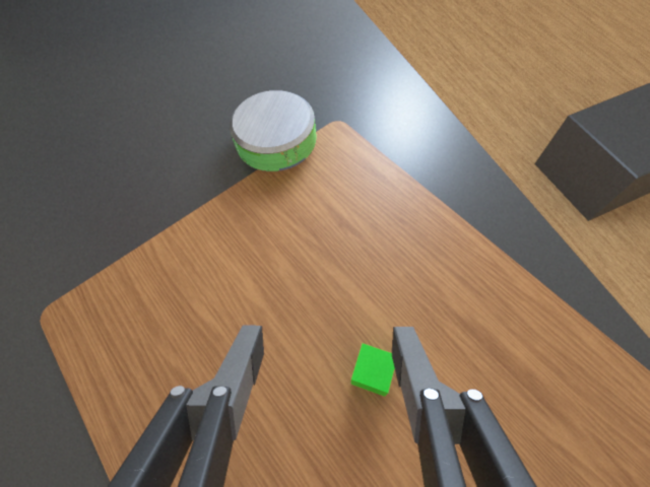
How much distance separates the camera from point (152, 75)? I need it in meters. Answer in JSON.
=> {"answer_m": 0.45}
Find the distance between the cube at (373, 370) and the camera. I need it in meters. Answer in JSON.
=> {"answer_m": 0.25}
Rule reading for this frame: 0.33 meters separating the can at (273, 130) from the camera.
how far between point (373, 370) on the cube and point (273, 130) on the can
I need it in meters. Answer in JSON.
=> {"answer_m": 0.22}
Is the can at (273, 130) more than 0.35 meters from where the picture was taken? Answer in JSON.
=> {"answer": false}
